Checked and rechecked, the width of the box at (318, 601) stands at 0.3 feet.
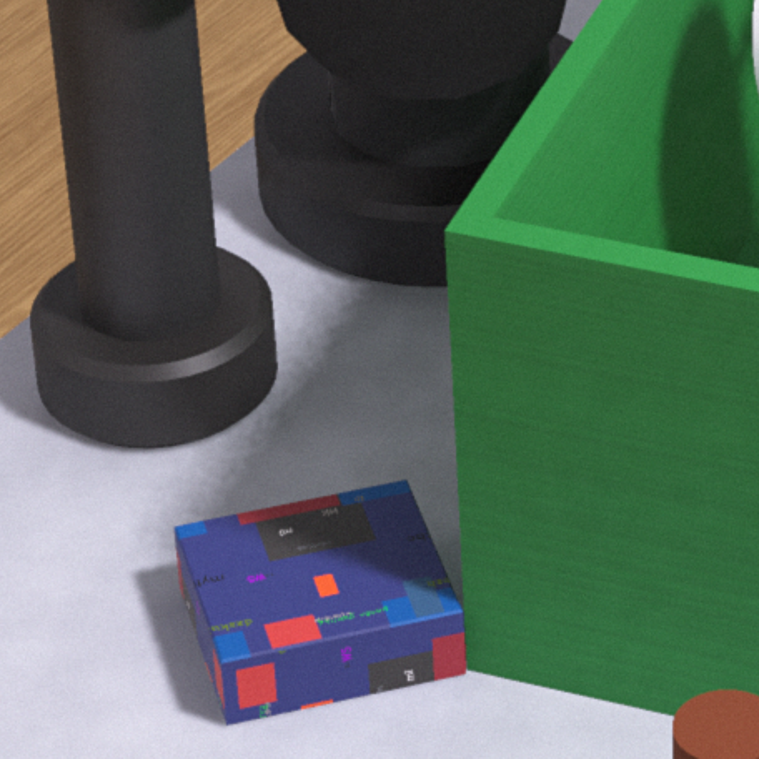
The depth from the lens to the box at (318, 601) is 5 feet.
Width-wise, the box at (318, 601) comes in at 0.3 feet.
